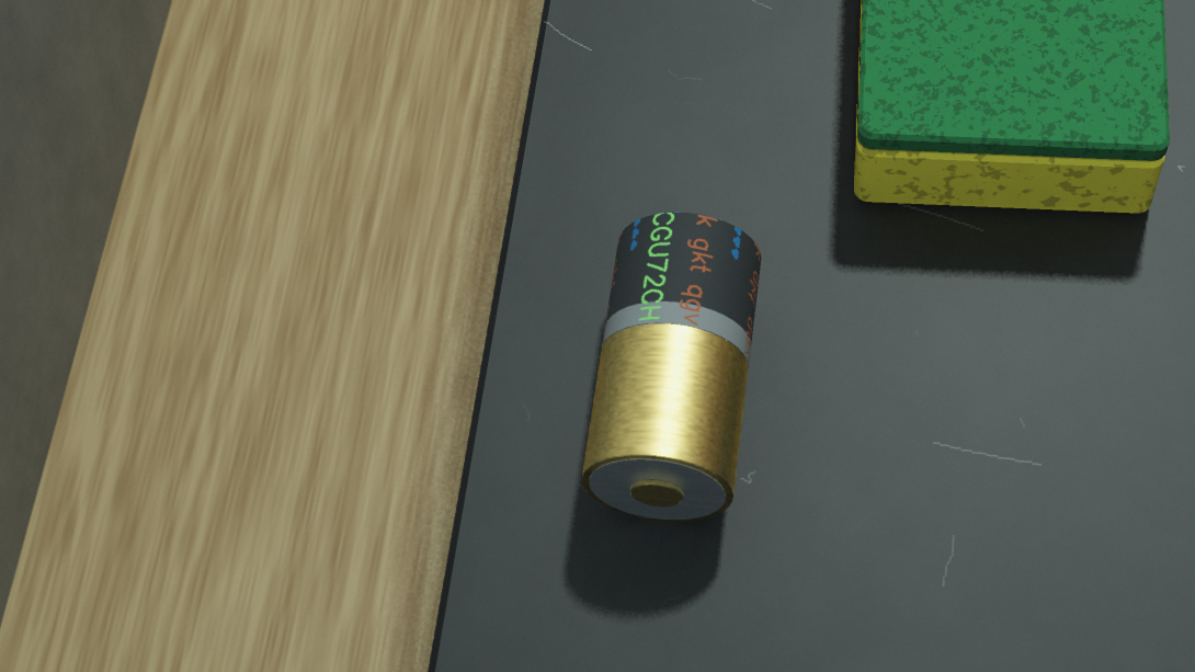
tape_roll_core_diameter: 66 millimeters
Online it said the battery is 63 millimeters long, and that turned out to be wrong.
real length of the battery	68 millimeters.
